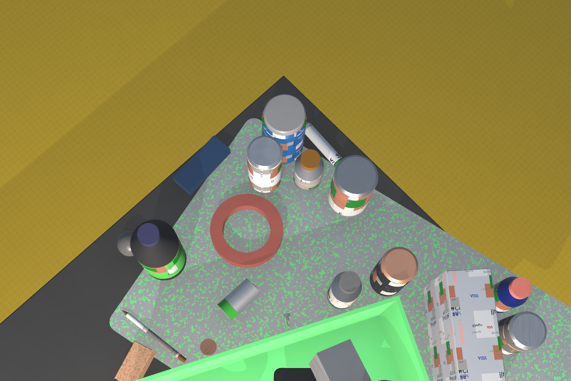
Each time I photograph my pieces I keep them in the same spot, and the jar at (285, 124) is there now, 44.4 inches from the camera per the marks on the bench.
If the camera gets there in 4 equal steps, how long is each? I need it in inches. 11.1 inches.
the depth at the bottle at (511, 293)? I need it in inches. 43.4 inches.
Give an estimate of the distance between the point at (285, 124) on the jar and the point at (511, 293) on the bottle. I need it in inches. 16 inches.
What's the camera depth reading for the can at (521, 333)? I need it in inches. 41.9 inches.
